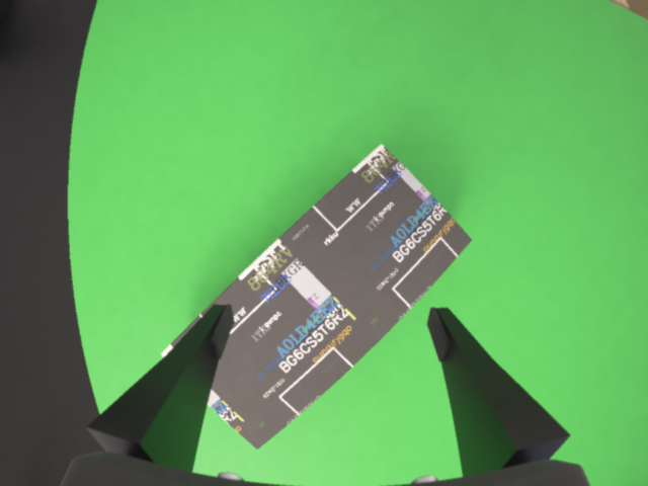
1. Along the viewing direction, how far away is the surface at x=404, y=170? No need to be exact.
18cm
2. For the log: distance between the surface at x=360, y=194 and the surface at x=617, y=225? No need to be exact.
28cm
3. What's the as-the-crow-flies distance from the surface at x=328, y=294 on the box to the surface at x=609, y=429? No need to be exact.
34cm
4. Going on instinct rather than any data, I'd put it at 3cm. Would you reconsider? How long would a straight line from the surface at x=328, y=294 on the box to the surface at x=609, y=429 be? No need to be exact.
34cm
